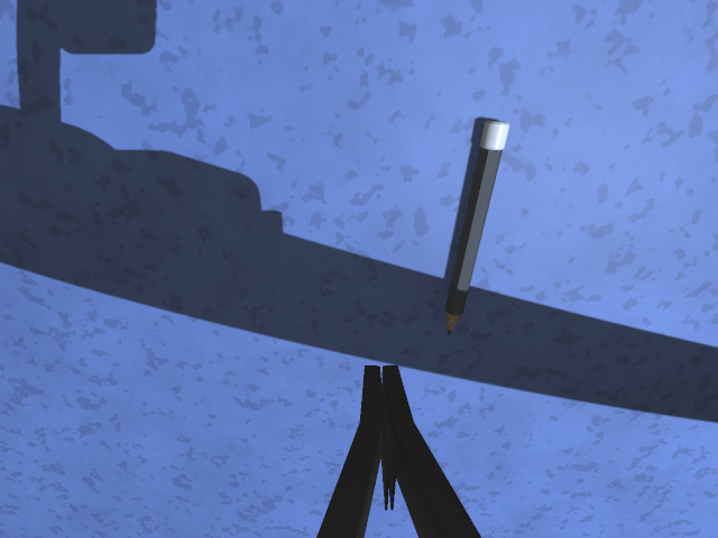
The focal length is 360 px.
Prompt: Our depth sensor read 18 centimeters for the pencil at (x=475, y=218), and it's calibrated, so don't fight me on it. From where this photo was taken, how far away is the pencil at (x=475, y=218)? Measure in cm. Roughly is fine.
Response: It's 18 centimeters.

